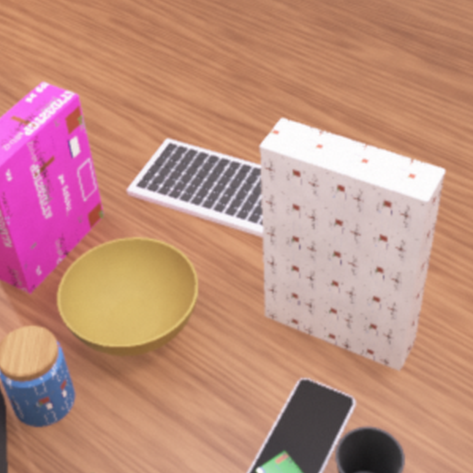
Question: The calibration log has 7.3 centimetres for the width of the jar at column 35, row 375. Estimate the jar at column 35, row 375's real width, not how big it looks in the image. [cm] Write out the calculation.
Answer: Physical size = 7.3 cm (from the question)
No estimate is needed, so the answer is 7.3 cm.
